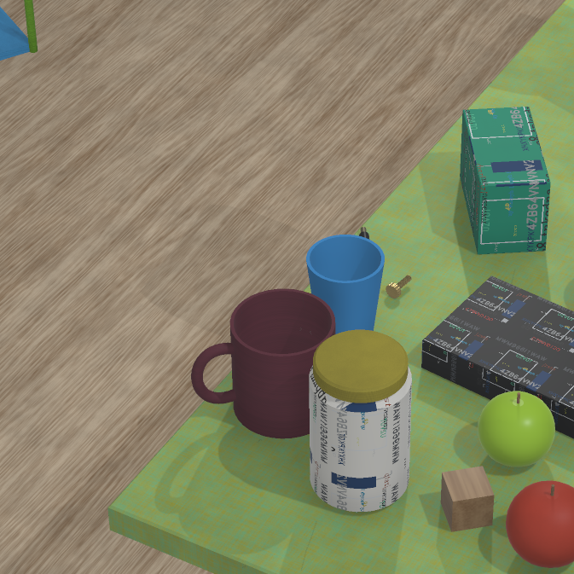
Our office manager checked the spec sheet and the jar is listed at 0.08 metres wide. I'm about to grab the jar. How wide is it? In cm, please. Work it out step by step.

True size ≈ 8.0 cm (your figure)
There's nothing to calculate: the width is 8.0 cm.
